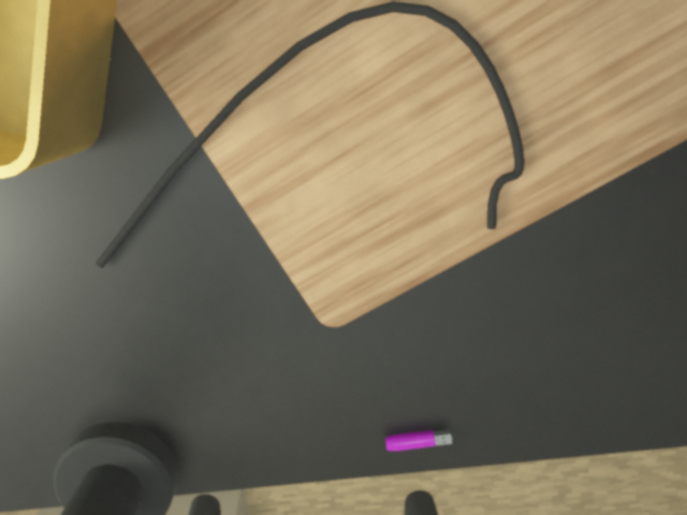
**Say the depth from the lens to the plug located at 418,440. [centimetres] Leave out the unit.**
40.7

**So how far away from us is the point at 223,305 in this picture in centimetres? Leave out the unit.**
37.8

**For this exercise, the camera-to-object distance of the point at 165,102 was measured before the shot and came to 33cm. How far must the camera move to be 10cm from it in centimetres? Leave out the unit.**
23

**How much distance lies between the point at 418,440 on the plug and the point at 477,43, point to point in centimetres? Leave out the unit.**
27

